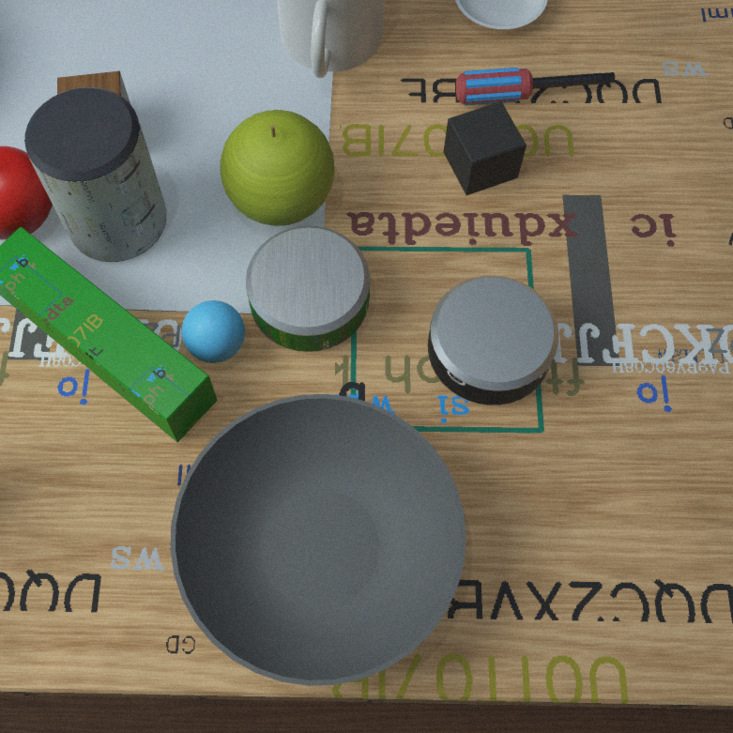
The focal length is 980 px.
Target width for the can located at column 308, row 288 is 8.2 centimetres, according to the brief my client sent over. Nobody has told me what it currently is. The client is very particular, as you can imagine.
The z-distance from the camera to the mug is 72.3 centimetres.
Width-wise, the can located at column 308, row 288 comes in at 8.3 centimetres.
